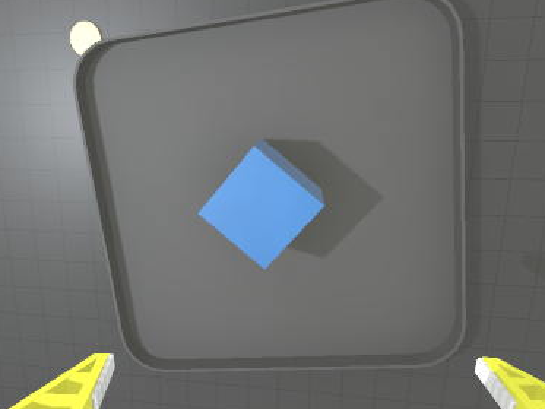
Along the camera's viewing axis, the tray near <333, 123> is 31 centimetres out.
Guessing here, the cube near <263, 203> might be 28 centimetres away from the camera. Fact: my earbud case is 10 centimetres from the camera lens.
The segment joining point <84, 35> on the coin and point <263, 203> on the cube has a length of 18 centimetres.
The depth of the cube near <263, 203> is 27 centimetres.
